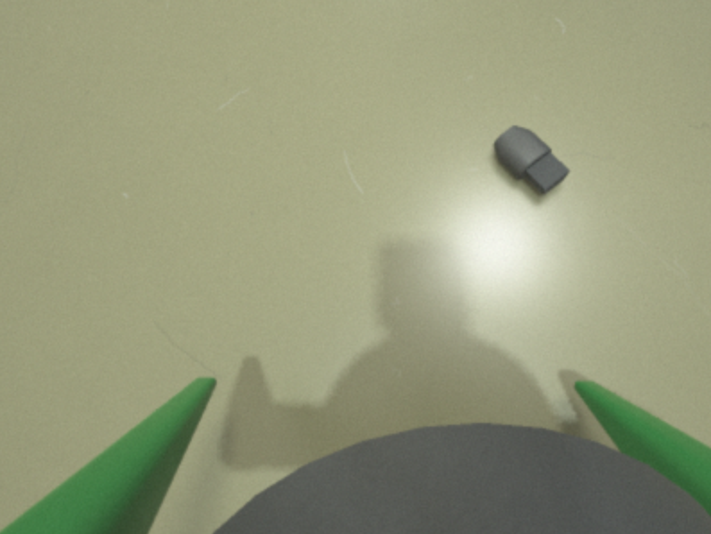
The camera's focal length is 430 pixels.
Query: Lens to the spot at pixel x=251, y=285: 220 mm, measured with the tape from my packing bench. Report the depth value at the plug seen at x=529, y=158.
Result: ~193 mm
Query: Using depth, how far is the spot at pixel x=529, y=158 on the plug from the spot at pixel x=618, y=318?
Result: ~79 mm
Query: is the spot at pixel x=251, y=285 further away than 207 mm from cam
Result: yes
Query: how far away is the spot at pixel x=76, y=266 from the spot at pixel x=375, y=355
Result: ~172 mm
